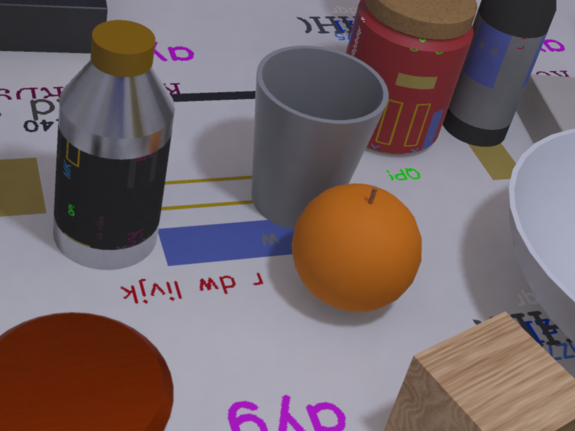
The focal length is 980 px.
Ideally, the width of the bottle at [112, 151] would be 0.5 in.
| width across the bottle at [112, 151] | 2.2 in. |
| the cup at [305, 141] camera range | 20.5 in. |
